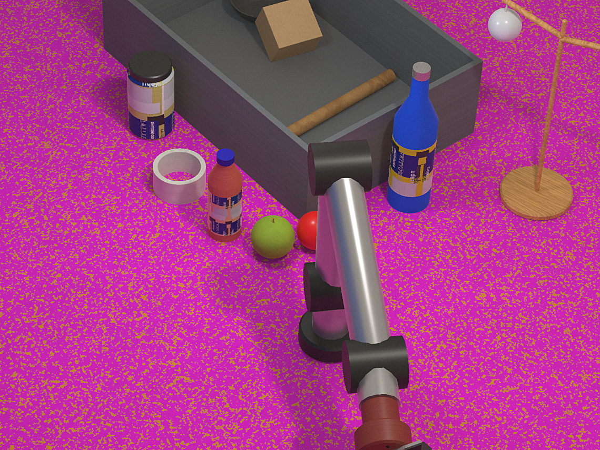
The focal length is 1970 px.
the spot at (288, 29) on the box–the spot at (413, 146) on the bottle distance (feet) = 1.5
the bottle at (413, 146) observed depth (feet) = 11
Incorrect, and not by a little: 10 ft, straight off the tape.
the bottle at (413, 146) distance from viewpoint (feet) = 10
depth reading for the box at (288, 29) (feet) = 11
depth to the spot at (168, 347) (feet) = 9.6
